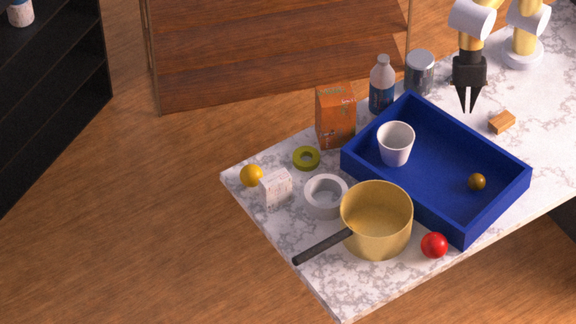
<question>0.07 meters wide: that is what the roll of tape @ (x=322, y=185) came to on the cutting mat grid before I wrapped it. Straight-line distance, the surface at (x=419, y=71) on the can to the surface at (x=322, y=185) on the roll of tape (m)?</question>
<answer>0.29 meters</answer>
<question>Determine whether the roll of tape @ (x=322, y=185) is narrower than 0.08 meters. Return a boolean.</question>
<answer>true</answer>
